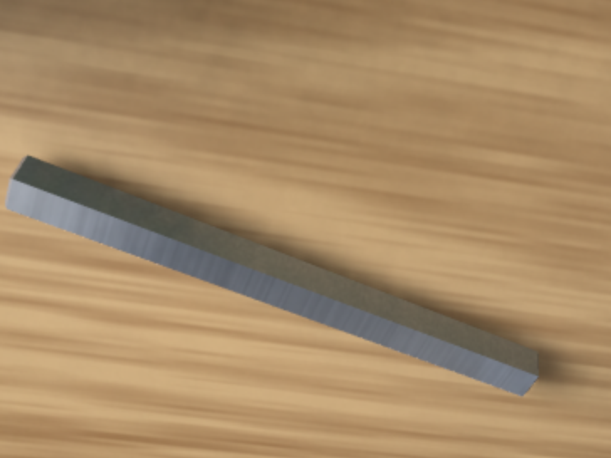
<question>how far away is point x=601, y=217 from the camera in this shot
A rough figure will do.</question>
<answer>8 cm.</answer>
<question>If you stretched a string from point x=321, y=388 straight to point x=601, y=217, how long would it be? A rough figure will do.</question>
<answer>5 cm.</answer>
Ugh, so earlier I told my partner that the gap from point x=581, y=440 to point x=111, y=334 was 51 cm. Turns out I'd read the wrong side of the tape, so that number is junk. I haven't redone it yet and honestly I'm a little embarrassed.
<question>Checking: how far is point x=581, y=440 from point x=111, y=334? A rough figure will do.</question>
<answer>8 cm.</answer>
